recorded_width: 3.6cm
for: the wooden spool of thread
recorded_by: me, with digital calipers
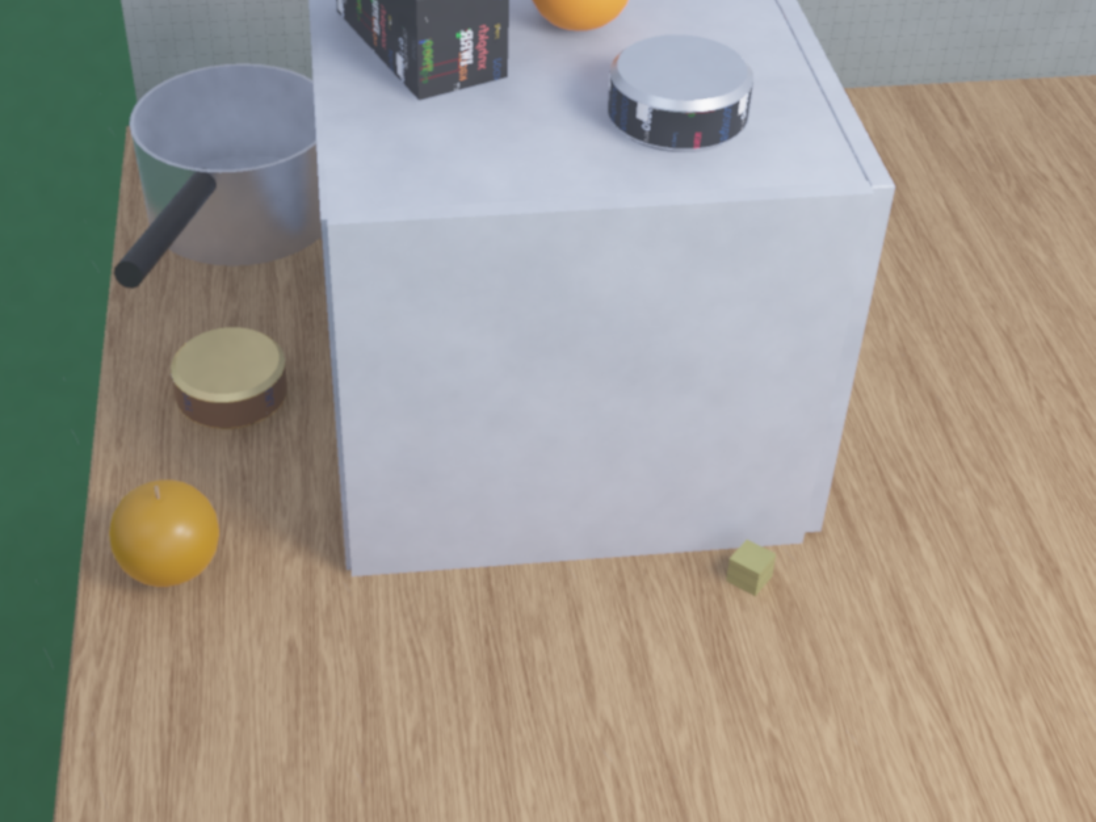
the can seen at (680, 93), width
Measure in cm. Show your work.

Depth ≈ 93.5 cm
Opposite edges: (610, 87), (750, 99)
Size in pixels = √((750 - 610)² + (99 - 87)²) = 141 px
Focal length ≈ 1600 px
Physical size = depth · size in pixels / focal length = 93.5 · 141 / 1600 = 8.2 cm
